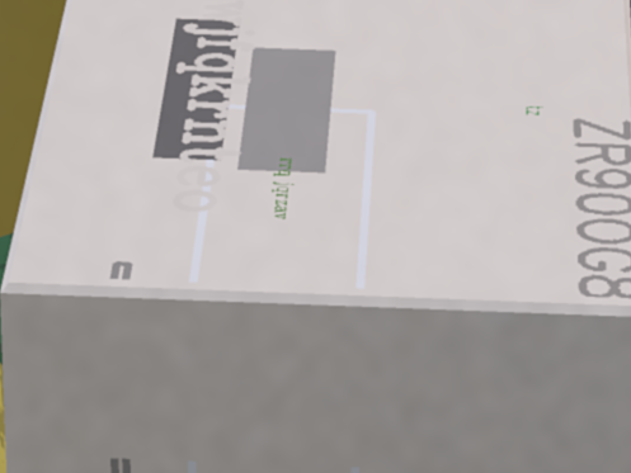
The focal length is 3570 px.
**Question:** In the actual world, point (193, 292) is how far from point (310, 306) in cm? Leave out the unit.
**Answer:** 1.2

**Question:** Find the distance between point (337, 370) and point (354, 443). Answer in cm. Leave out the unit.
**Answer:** 0.9

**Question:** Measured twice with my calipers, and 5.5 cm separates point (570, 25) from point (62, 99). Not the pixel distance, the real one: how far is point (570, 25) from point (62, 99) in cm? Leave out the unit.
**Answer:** 5.5

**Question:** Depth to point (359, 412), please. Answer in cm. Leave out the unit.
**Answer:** 33.4

